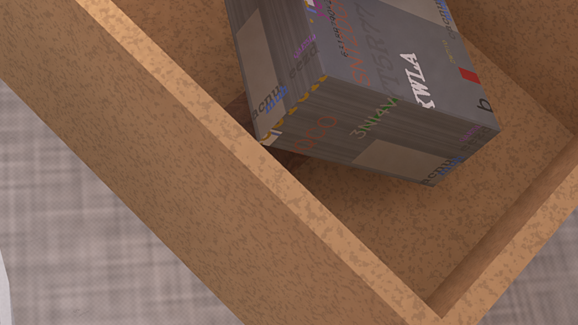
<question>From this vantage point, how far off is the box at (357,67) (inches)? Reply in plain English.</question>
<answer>About 13.1 in.</answer>
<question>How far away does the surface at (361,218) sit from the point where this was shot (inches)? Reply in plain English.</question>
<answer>The surface at (361,218) sits about 16.1 in away.</answer>
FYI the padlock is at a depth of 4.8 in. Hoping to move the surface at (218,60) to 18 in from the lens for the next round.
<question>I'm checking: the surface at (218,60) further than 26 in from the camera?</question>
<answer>No.</answer>
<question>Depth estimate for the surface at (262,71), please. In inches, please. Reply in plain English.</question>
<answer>It's 13.8 in away.</answer>
